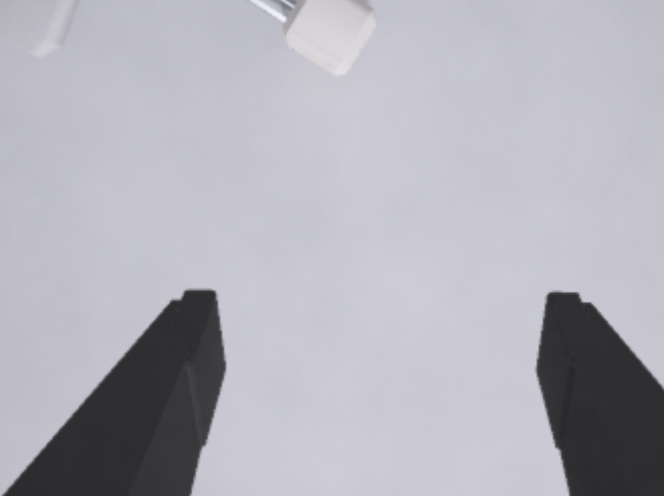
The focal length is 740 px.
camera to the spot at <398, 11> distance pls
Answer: 252 mm.
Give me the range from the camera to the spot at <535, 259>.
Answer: 264 mm.
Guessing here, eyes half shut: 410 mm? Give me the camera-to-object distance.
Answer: 264 mm.
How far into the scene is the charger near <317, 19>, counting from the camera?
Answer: 226 mm.
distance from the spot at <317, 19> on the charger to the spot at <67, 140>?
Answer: 98 mm.
